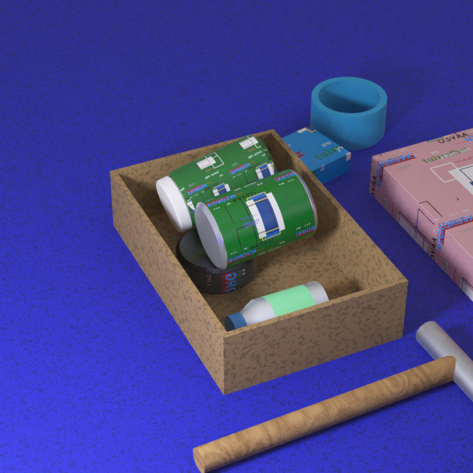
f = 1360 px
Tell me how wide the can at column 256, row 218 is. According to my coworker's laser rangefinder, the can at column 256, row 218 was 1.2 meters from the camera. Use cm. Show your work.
Depth ≈ 120.0 cm (from the question)
Opposite edges: (243, 185), (269, 252)
Span in pixels = √((269 − 243)² + (252 − 185)²) = 72 px
Actual span = depth × span in pixels / focal length = 120.0 × 72 / 1360 = 6.4 cm
